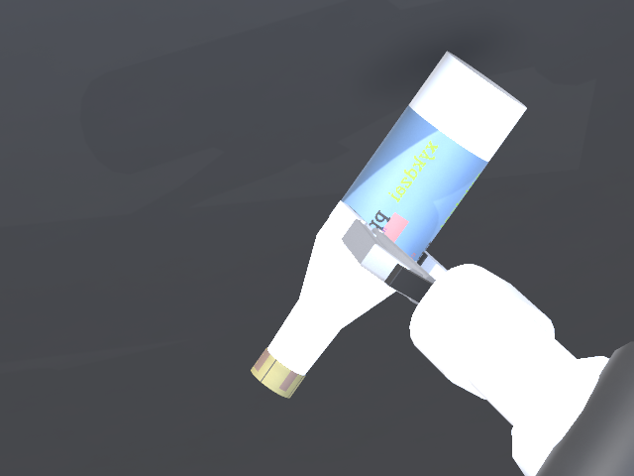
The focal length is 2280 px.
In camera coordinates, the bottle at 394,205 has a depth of 1.37 m.
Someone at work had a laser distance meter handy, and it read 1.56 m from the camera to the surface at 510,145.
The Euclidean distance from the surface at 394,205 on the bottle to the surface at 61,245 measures 0.26 m.
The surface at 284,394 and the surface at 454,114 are 0.2 m apart.
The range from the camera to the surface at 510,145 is 1.56 m.
